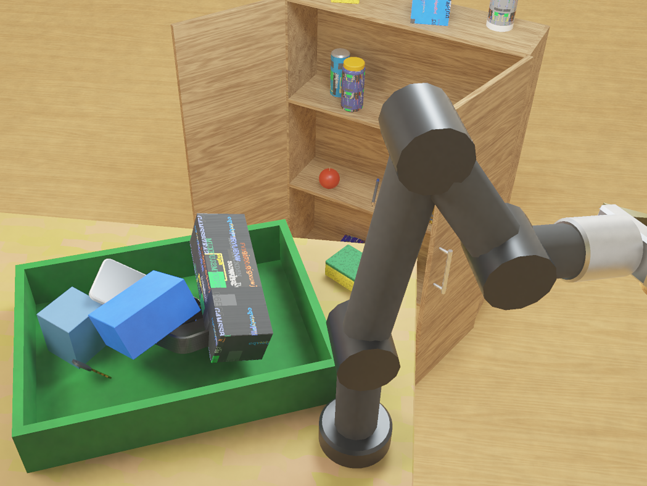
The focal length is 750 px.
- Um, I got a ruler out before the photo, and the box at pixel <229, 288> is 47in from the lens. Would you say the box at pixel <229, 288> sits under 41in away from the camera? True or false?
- false
